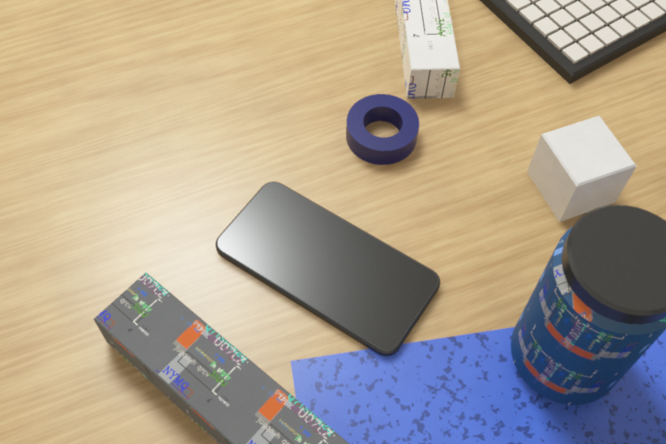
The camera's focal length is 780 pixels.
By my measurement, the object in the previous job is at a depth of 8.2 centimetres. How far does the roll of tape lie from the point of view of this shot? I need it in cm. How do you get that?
True size ≈ 5.8 cm
Edge pixels: (346, 129), (418, 129)
Size in the image = 418 - 346 = 72 px
Depth = focal length × true size / size in the image = 780 × 5.8 / 72 = 62.8 cm
